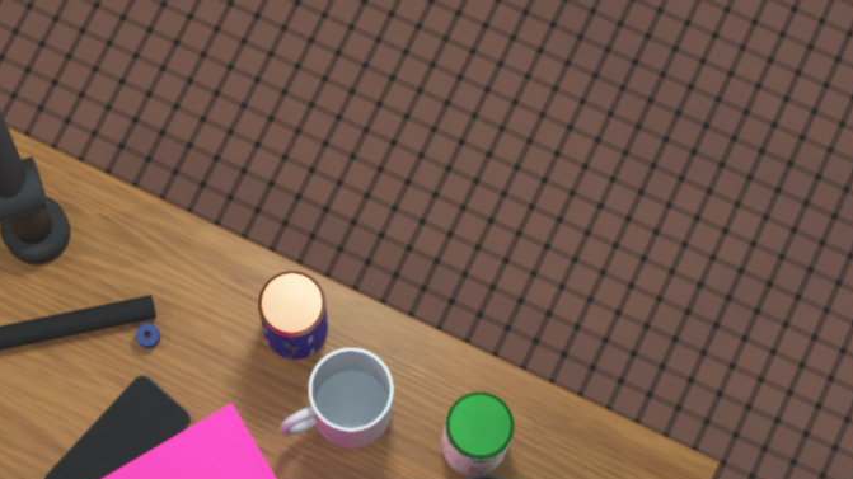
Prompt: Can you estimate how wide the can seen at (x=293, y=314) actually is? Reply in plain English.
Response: The can seen at (x=293, y=314) has a width of 0.06 metres.

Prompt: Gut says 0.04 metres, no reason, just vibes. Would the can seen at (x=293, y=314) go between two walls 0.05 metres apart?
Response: No

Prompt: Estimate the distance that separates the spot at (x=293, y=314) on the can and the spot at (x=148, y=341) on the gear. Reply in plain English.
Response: A straight line from the spot at (x=293, y=314) on the can to the spot at (x=148, y=341) on the gear would be 0.18 metres long.

